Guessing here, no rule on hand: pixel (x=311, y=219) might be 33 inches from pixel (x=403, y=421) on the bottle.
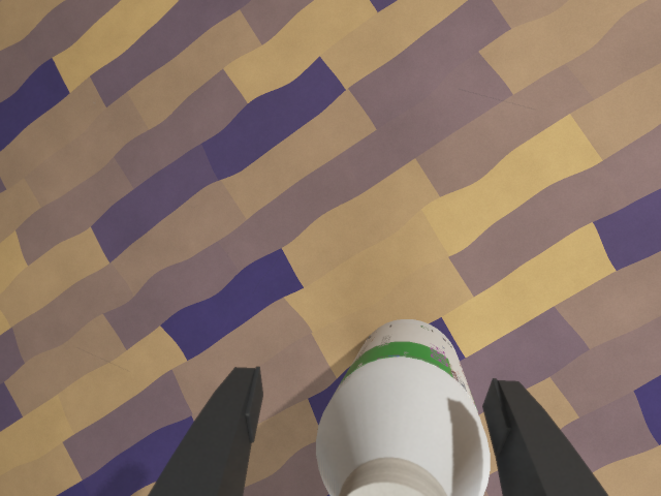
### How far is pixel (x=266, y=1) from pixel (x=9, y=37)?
roughly 8 inches

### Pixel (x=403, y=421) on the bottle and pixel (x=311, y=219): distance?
roughly 6 inches

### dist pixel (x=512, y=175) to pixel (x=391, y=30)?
roughly 4 inches

